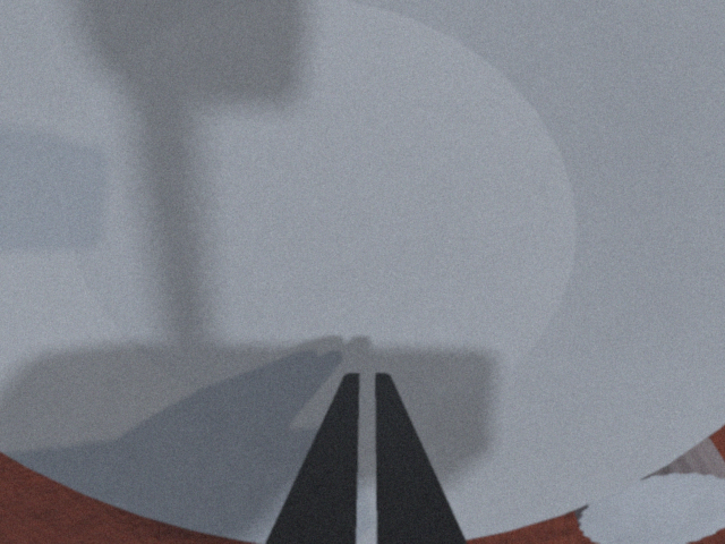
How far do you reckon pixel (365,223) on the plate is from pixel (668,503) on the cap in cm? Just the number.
15.2
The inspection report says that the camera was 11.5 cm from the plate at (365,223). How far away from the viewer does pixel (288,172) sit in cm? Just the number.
10.8
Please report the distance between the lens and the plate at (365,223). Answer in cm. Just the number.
11.5
